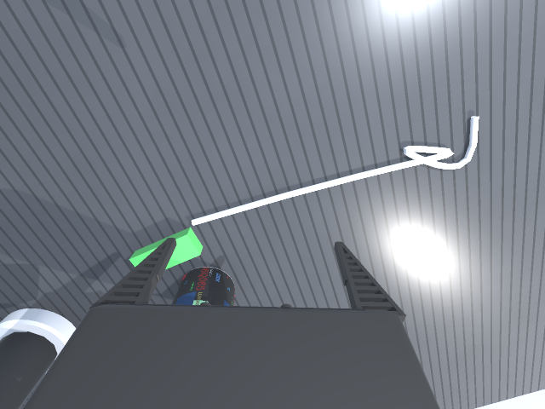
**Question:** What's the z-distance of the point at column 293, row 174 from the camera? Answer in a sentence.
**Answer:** Measured from the camera, the point at column 293, row 174 is 27.2 centimeters away.

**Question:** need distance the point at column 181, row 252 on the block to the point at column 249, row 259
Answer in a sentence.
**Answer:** Taking depth into account, the point at column 181, row 252 on the block and the point at column 249, row 259 are 7.7 centimeters apart.

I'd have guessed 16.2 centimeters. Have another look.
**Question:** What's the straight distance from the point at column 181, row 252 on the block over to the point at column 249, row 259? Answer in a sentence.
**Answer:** The Euclidean distance from the point at column 181, row 252 on the block to the point at column 249, row 259 measures 7.7 centimeters.

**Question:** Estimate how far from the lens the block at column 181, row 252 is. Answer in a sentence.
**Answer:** The block at column 181, row 252 has a depth from the camera of 27.9 centimeters.

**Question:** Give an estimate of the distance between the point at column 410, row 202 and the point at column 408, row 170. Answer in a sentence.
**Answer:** Measured in 3D, the distance from the point at column 410, row 202 to the point at column 408, row 170 is 3.8 centimeters.

